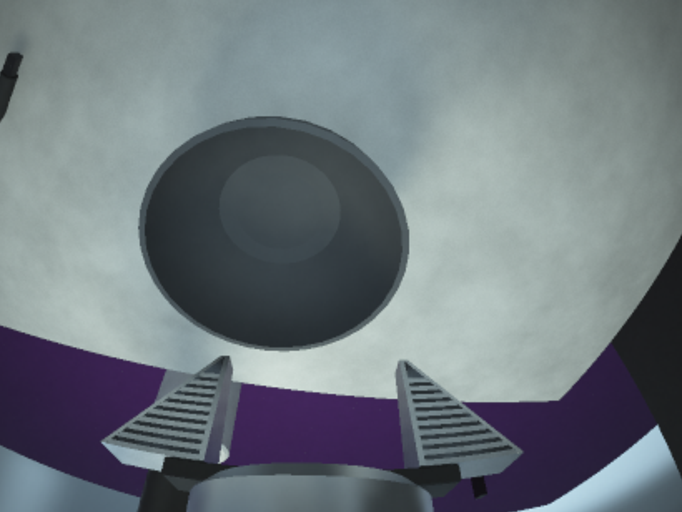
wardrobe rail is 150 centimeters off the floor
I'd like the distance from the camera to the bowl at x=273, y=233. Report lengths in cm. 18.8 cm.
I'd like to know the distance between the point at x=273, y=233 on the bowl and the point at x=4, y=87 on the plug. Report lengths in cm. 17.9 cm.
